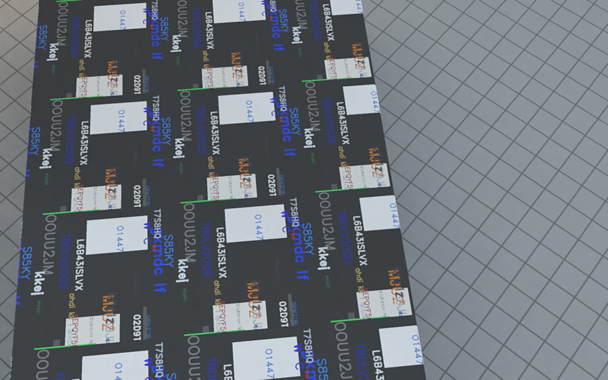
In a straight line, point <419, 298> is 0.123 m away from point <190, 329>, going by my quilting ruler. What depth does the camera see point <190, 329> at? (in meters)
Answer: 0.286
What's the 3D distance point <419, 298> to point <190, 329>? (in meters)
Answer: 0.123
